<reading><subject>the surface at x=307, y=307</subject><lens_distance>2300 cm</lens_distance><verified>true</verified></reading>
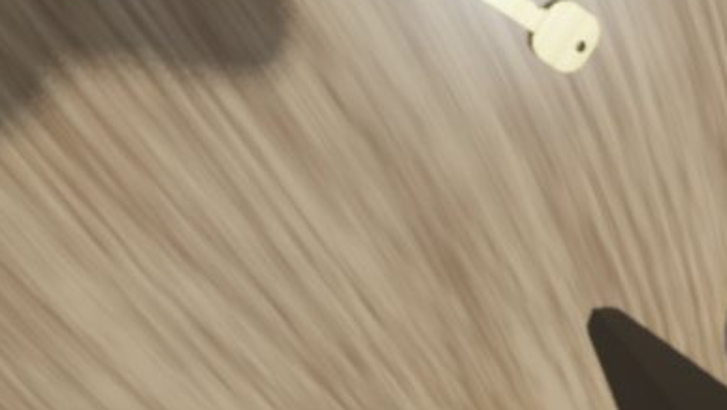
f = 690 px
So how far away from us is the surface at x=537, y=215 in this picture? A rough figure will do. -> 22 cm.
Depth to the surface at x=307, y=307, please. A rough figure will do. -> I think there's been a mix-up: it looks like 22 cm, not 2300 cm.
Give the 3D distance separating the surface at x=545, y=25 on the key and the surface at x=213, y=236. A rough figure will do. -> 12 cm.
